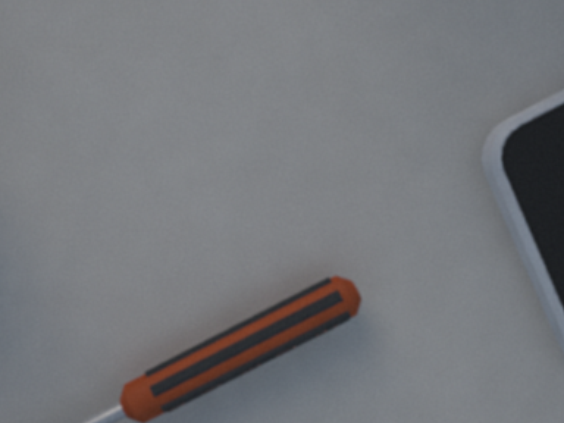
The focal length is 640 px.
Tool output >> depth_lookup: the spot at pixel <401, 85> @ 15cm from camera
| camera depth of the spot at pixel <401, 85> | 15cm. |
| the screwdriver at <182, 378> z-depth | 13.5cm. |
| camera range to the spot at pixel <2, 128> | 13.7cm. |
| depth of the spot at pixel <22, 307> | 14cm. |
